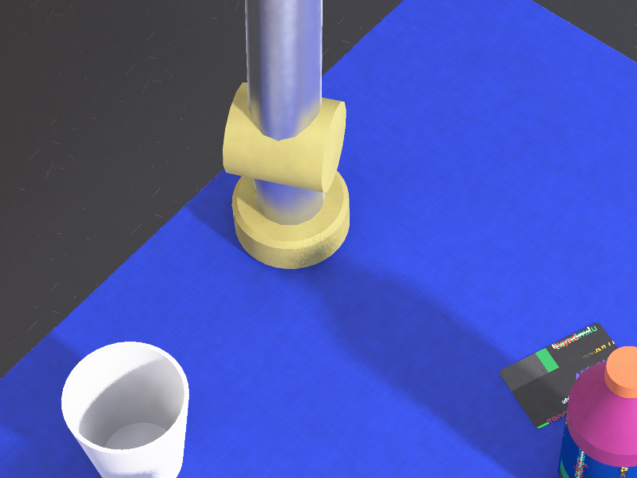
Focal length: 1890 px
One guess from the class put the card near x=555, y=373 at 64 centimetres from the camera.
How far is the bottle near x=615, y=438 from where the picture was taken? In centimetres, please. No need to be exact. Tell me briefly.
The depth of the bottle near x=615, y=438 is 119 centimetres.
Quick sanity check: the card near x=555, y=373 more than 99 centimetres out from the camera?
Yes
